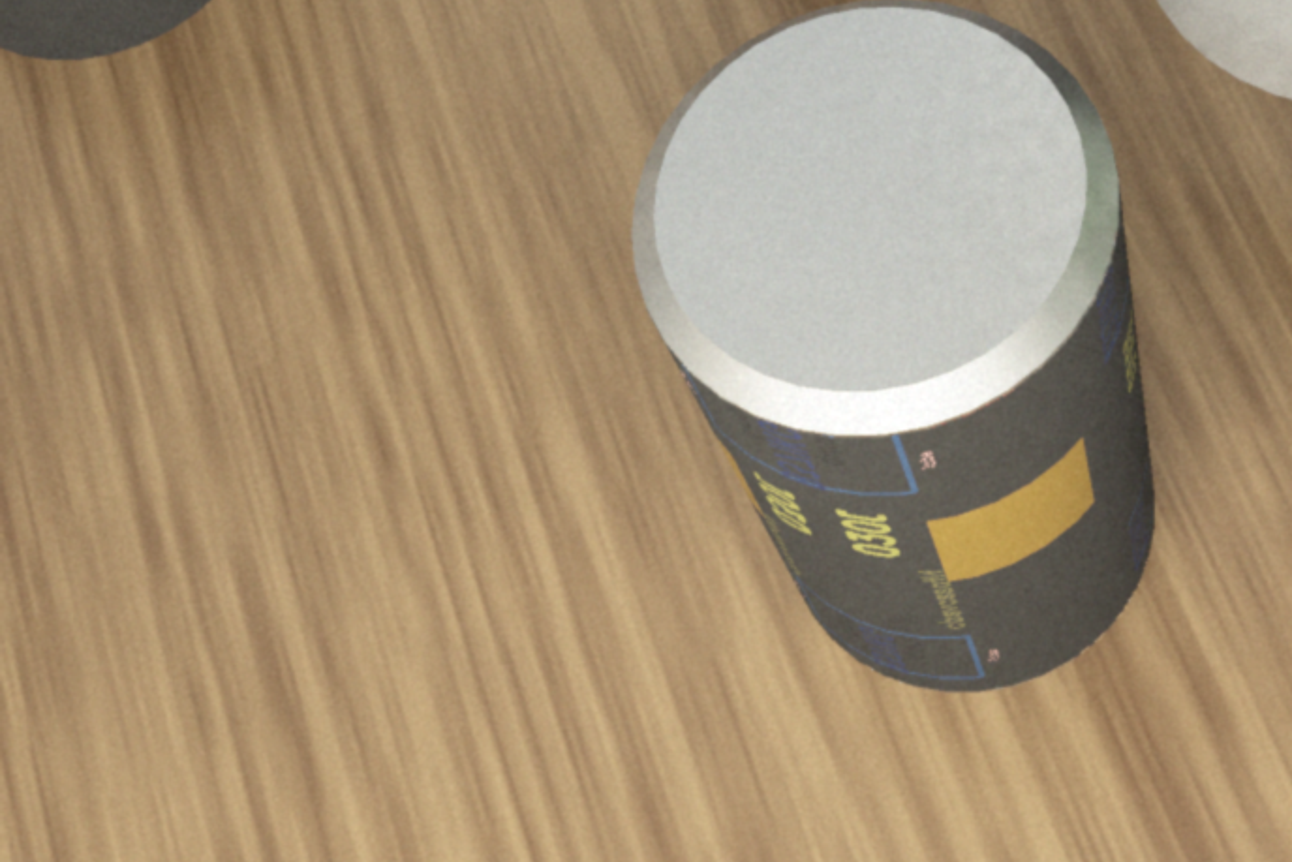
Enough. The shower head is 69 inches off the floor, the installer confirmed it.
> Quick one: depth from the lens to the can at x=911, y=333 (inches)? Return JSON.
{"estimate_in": 12}
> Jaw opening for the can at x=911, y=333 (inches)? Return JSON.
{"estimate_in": 2.6}
